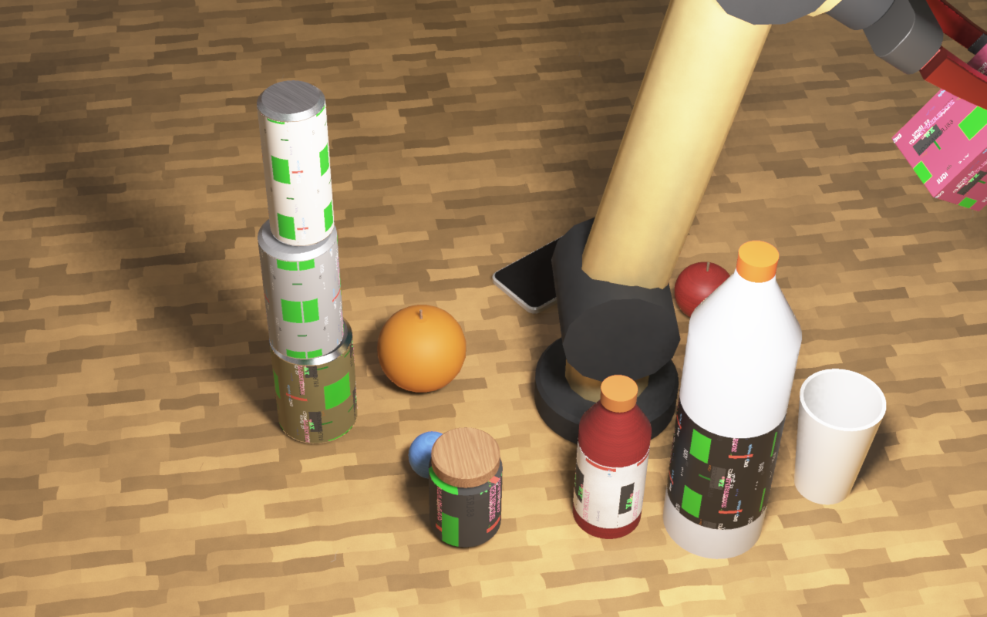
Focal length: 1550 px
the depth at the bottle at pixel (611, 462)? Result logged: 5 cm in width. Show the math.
Real span = 5.0 cm (as stated)
Edge pixels: (577, 453), (648, 460)
Span in the image = sqrt((648 - 577)^2 + (460 - 453)^2) = 71 px
Depth = focal length * real span / span in the image = 1550 * 5.0 / 71 = 109.2 cm
